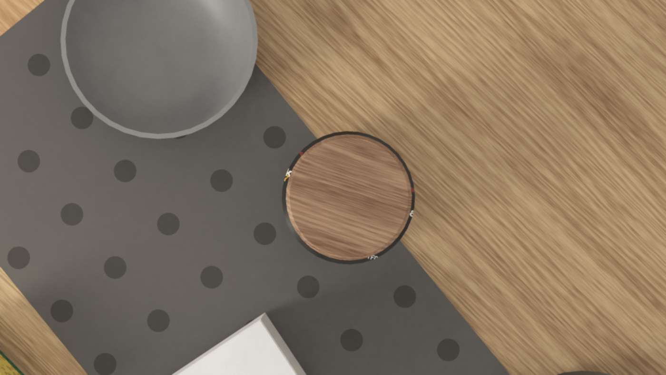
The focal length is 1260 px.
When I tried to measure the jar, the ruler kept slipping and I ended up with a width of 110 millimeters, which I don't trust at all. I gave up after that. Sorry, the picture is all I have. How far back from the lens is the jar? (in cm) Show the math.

Actual span: about 7.0 cm
Endpoints: (301, 244), (395, 150)
Span in the image = sqrt((395 - 301)^2 + (244 - 150)^2) = 133 px
Depth = focal length * actual span / span in the image = 1260 * 7.0 / 133 = 66.3 cm
